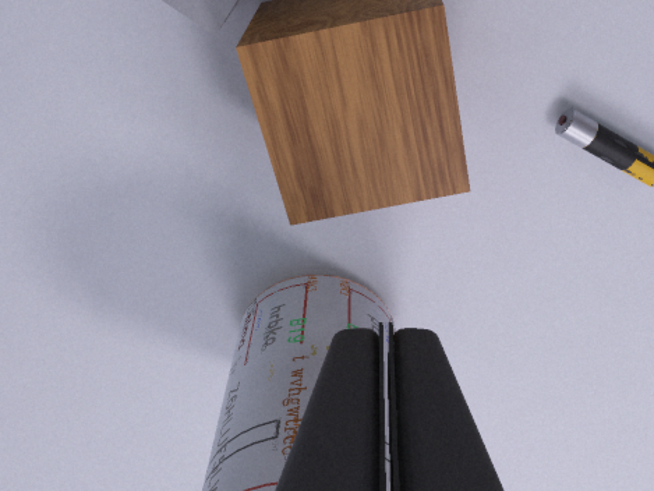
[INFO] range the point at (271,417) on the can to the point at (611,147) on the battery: 15 cm.
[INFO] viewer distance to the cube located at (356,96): 17 cm.
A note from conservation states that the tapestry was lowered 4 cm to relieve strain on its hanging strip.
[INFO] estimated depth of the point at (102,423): 32 cm.
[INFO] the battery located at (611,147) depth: 22 cm.
